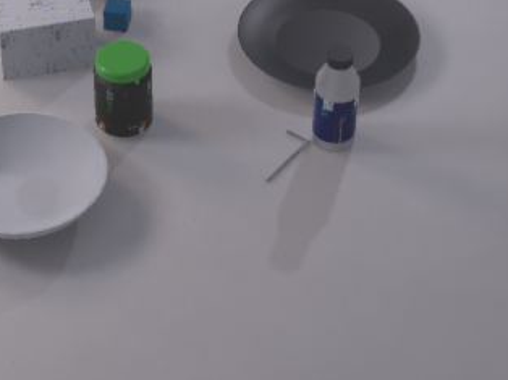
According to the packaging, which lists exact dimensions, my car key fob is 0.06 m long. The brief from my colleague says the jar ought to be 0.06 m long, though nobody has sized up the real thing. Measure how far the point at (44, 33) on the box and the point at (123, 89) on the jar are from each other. 0.15 m
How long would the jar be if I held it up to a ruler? 0.11 m
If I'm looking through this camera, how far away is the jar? 1.78 m
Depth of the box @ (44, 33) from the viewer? 1.88 m
